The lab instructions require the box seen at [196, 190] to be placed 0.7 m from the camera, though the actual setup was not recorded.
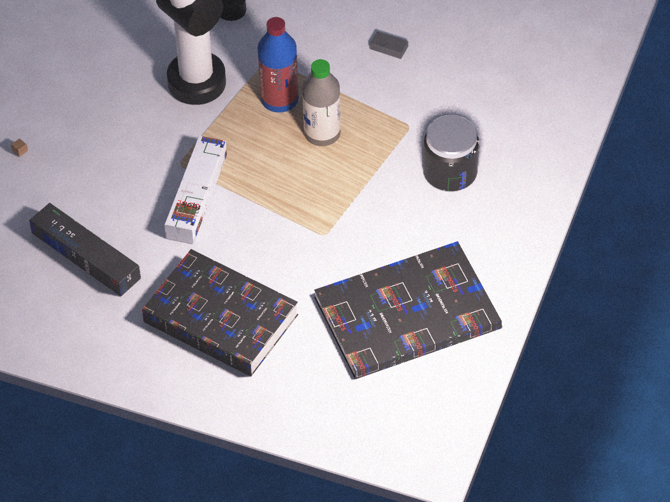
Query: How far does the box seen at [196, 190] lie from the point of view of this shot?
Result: About 3.8 m from the camera.
